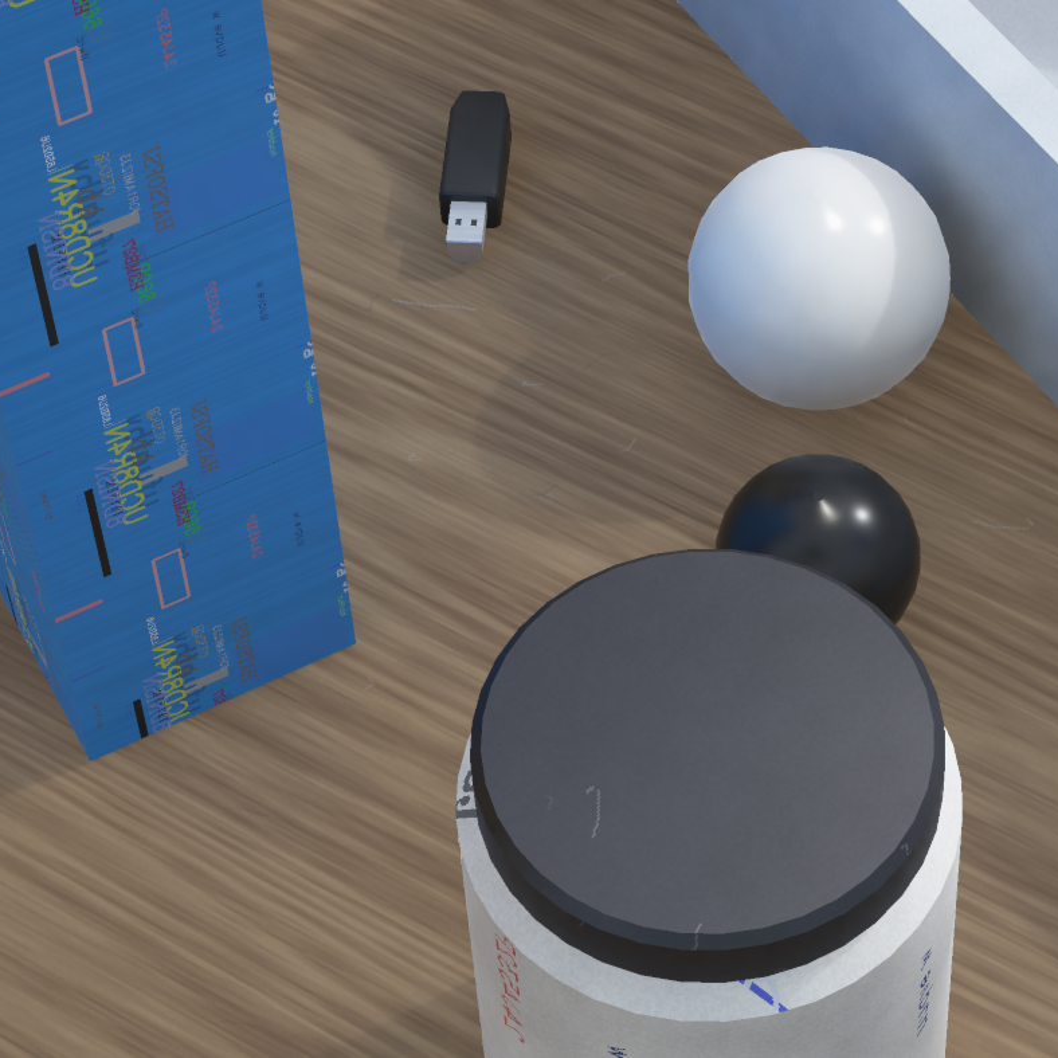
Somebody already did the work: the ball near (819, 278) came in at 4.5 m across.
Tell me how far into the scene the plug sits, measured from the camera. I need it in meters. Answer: around 0.925 m
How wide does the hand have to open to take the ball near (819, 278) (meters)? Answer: It looks closer to 0.055 m, so I'd double-check that 4.5 m.
